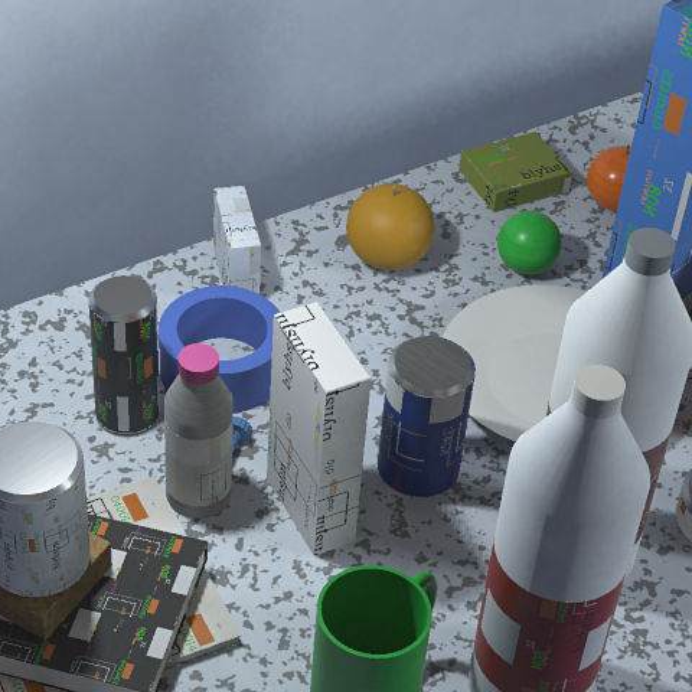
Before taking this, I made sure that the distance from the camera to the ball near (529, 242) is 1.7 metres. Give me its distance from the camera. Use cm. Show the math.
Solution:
Distance from the camera ≈ 170.0 cm (as stated)
Answer: 170.0 cm
